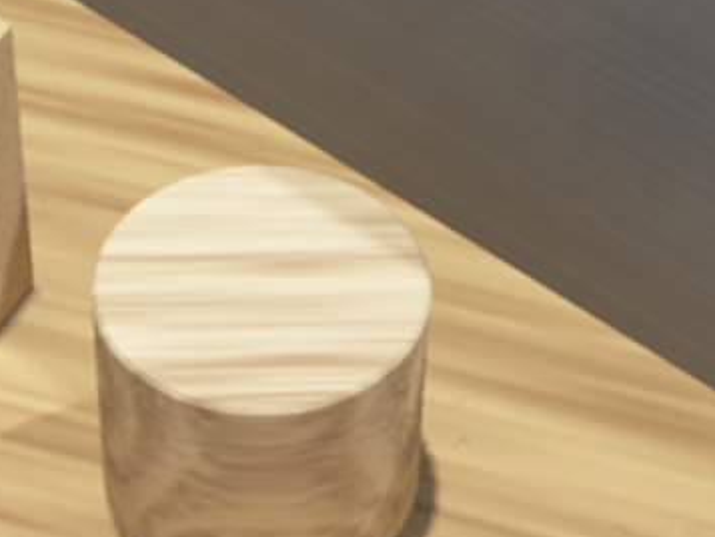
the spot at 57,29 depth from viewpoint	49 cm
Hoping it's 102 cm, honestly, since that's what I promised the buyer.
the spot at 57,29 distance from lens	49 cm
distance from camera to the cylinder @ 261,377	37 cm
